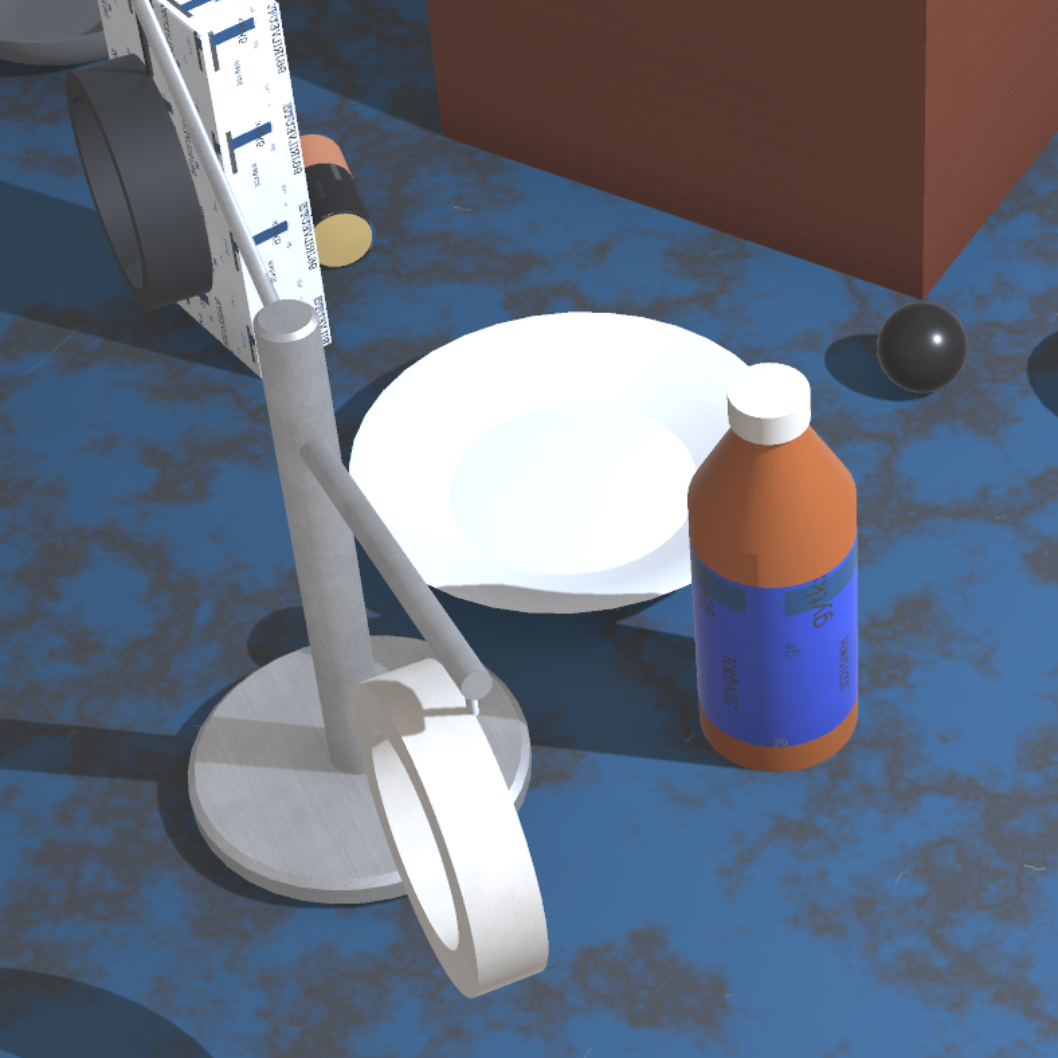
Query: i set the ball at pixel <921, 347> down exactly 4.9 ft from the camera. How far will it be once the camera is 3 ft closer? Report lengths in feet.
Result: 1.9 ft
